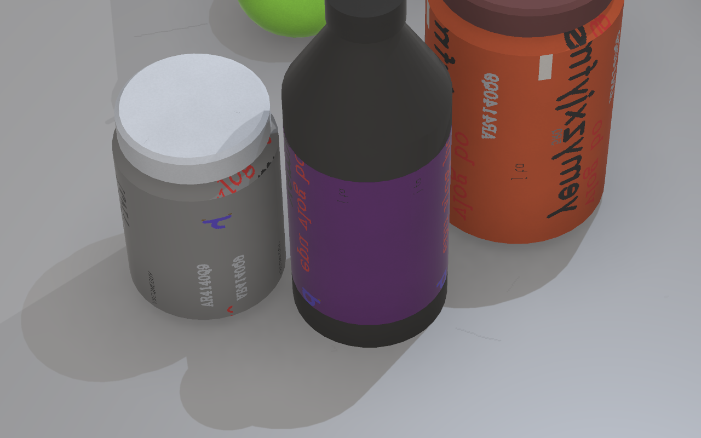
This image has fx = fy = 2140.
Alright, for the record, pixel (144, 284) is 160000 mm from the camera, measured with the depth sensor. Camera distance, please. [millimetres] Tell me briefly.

About 884 mm, going by the photo. Is 160000 mm a typo?

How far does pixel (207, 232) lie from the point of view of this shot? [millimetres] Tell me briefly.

I'd say 844 mm.

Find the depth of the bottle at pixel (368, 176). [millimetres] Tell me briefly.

The bottle at pixel (368, 176) sits about 803 mm away.

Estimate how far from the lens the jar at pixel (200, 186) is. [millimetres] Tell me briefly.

Looks like 829 mm.

